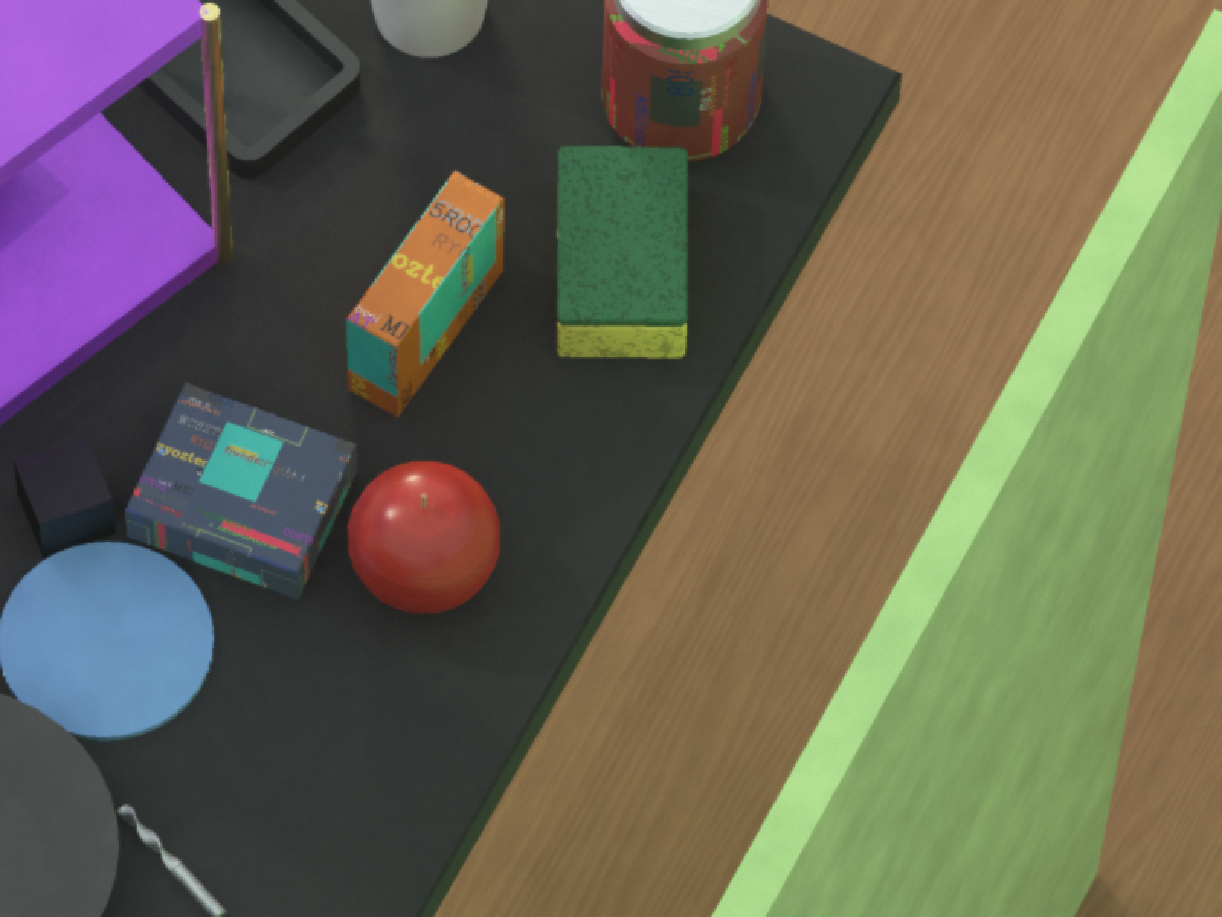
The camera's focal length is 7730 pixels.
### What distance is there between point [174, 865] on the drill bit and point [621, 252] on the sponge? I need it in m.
About 0.35 m apart.

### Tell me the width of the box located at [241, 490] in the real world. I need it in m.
0.09 m wide.

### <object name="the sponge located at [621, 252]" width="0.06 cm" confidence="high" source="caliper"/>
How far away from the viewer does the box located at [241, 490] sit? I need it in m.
I'd estimate 3.47 m.

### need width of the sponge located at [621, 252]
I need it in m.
It looks closer to 0.06 m, so I'd double-check that 0.06 cm.

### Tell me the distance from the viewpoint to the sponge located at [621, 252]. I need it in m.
3.51 m, roughly.

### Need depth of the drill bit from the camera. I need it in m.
I'd estimate 3.42 m.

